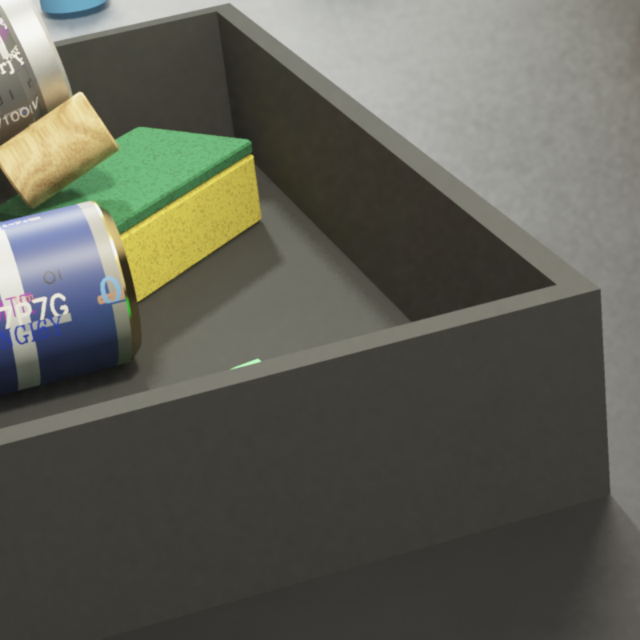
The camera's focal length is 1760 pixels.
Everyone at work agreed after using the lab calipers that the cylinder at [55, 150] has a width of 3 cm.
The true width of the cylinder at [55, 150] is 3 cm.
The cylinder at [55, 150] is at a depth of 77 cm.
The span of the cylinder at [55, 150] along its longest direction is 5 cm.
